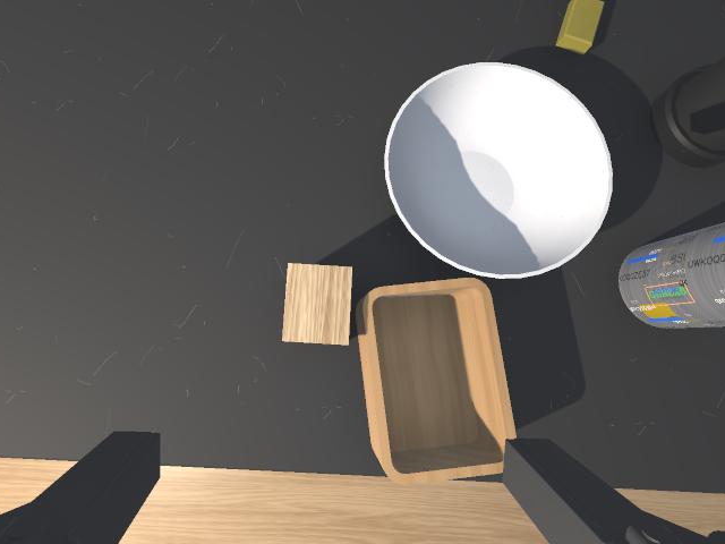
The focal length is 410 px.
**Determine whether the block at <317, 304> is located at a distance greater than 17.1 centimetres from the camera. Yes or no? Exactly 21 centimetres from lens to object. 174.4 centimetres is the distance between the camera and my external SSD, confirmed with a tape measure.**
yes

